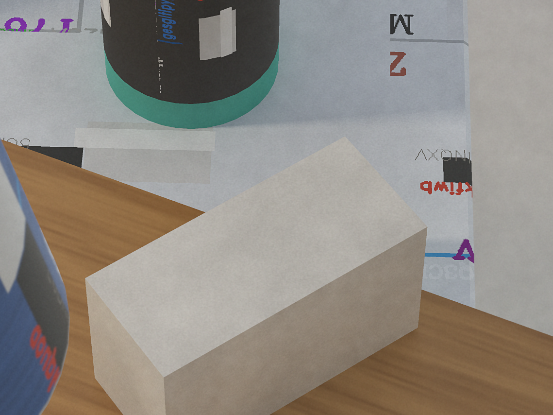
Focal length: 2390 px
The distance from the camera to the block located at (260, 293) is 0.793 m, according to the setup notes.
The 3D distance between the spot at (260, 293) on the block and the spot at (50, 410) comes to 0.095 m.
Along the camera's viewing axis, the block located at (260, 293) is 0.793 m out.
